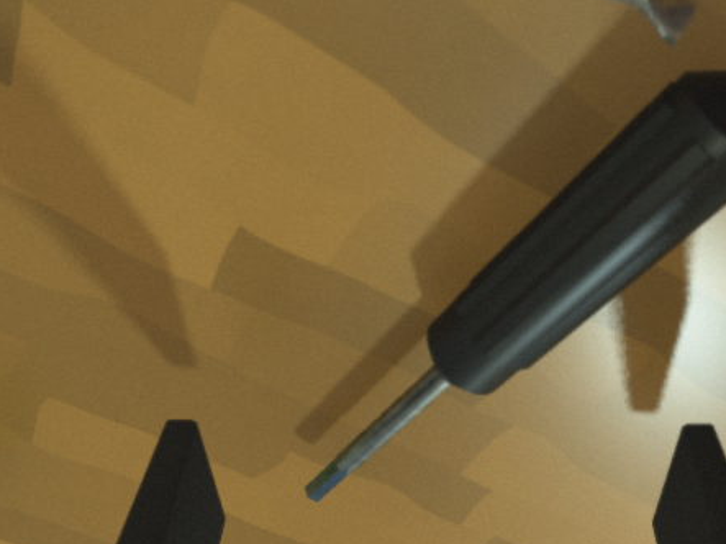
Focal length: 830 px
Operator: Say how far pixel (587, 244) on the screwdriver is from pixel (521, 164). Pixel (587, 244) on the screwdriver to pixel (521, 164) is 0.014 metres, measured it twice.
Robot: 0.014 metres.
